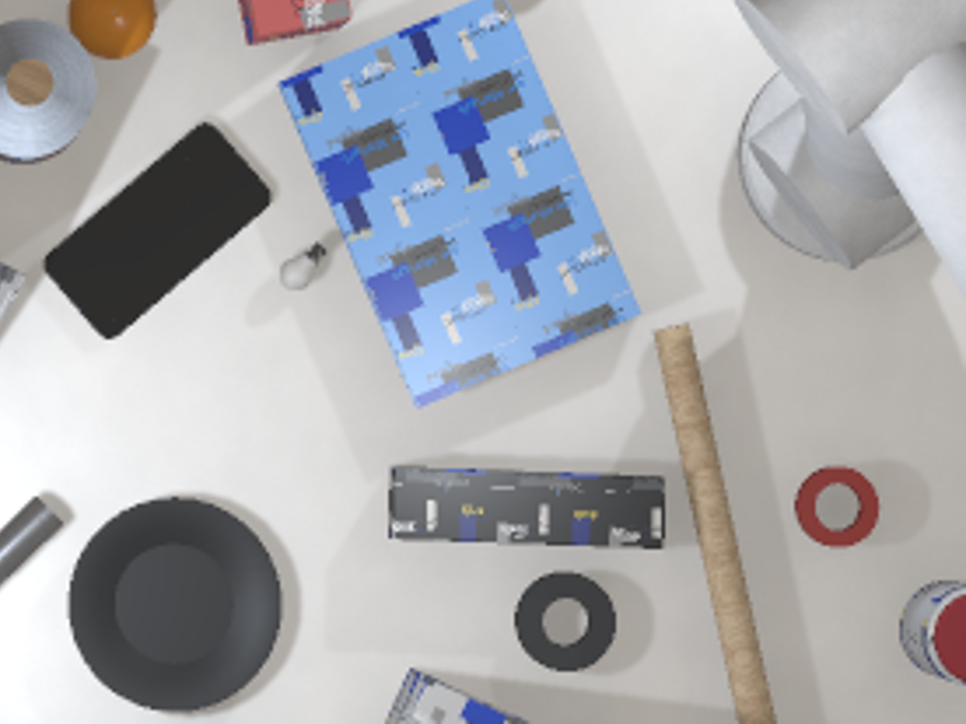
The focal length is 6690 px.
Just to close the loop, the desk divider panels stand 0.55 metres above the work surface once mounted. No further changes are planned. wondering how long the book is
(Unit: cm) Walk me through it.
Depth ≈ 451.0 cm
Opposite edges: (389, 35), (528, 359)
Span in the image = √((528 - 389)² + (359 - 35)²) = 353 px
Physical span = depth · span in the image / focal length = 451.0 · 353 / 6690 = 23.8 cm
